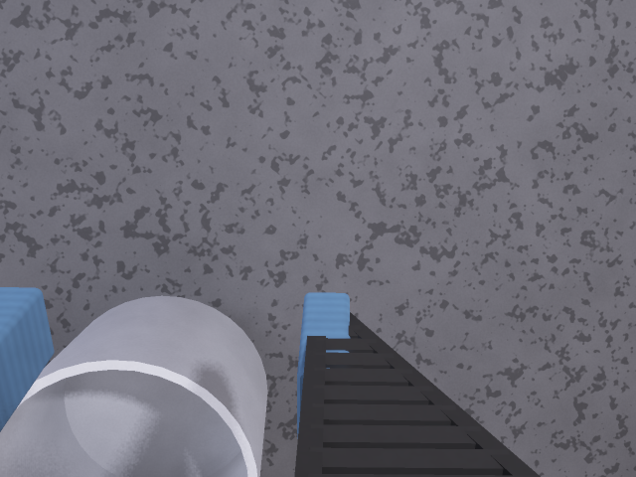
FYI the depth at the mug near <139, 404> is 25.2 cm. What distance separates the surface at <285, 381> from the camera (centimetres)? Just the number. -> 25.7
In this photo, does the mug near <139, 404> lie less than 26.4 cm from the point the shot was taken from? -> Yes.
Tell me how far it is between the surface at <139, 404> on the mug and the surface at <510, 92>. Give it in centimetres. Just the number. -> 18.8
